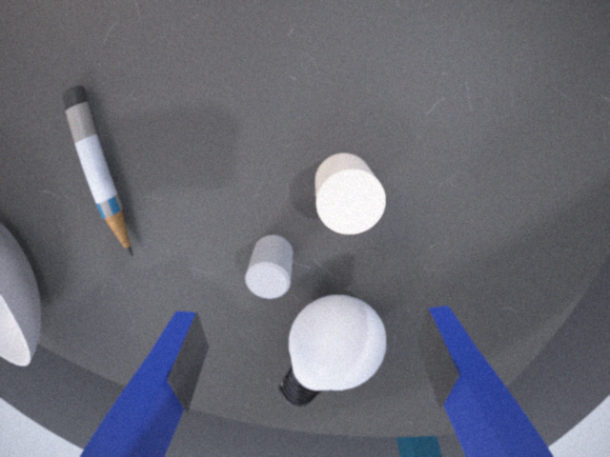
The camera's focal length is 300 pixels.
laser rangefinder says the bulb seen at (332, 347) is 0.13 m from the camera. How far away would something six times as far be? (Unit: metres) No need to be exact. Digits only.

0.78

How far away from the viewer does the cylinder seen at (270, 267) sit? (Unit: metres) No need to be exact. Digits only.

0.13

